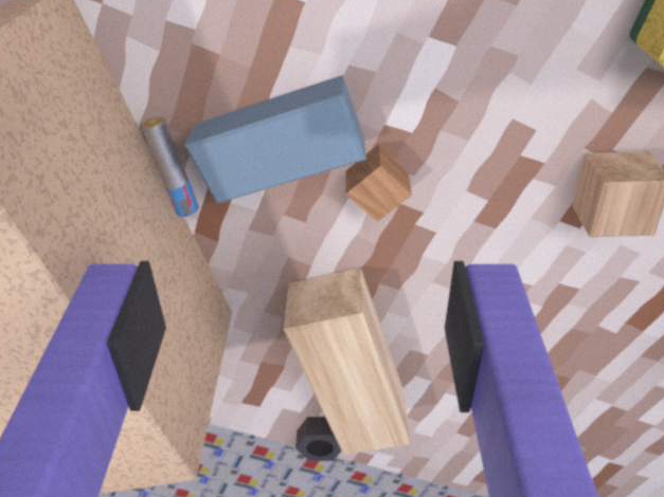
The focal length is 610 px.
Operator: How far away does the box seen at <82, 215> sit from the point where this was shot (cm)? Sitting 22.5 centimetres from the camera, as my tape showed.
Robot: 22.5
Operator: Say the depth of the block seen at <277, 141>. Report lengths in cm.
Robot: 26.3
